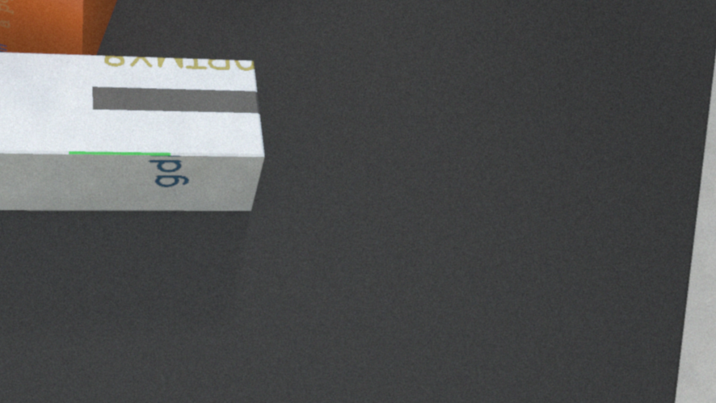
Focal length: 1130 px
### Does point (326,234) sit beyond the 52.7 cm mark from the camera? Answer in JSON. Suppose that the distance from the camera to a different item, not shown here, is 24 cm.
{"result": false}

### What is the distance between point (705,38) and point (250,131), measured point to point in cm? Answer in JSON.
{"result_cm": 26.2}

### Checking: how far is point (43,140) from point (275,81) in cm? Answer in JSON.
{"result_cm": 12.2}

